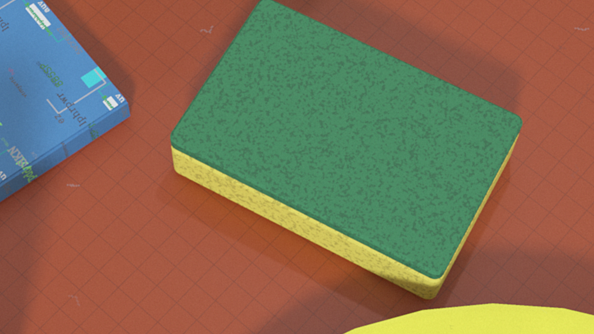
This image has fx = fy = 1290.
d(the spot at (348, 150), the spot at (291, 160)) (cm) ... 2
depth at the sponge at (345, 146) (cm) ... 43.9
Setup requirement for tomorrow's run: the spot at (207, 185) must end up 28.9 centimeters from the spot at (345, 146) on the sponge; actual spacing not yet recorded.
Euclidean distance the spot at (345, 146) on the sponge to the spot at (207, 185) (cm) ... 5.3
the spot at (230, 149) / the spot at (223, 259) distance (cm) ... 4
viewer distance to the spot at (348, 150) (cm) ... 43.8
